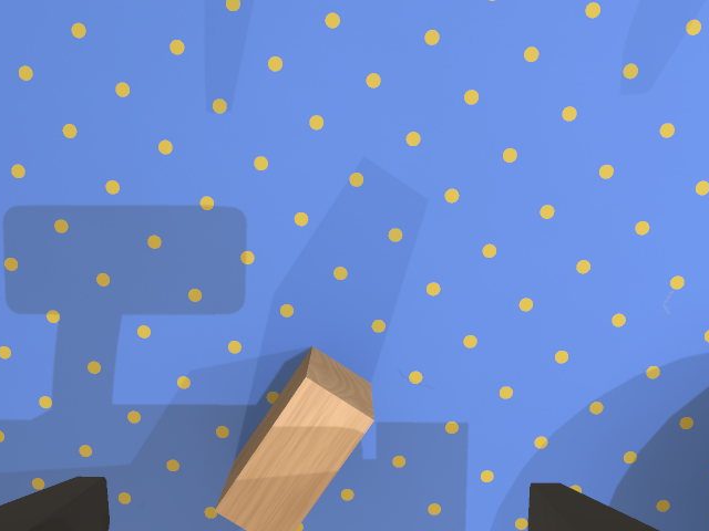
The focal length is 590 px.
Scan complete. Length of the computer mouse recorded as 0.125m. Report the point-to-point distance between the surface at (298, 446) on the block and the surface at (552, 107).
~0.111m.
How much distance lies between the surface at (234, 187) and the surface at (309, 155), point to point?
~0.023m.
